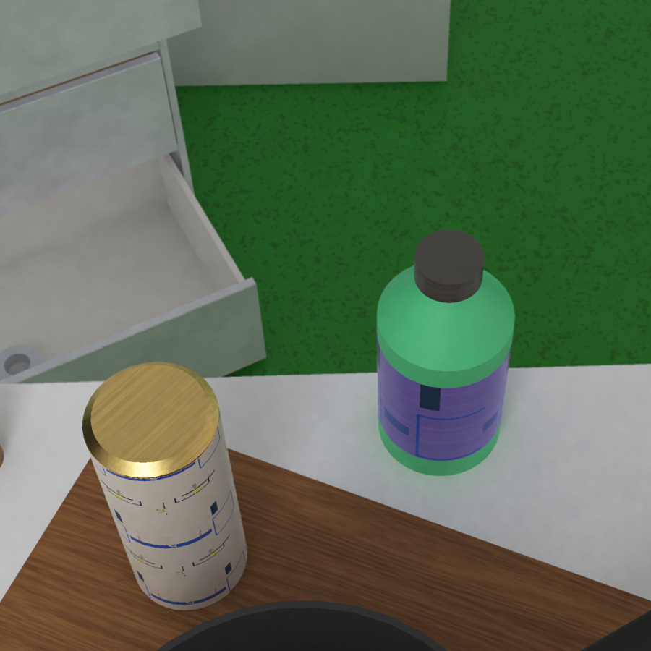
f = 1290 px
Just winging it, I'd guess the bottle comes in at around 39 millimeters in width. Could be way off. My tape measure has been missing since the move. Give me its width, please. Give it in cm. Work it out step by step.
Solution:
Distance ~ 58.6 cm
Edges: (377, 352), (510, 352)
Size in pixels = 510 - 377 = 133 px
Actual size = distance * size in pixels / focal length = 58.6 * 133 / 1290 = 6.0 cm
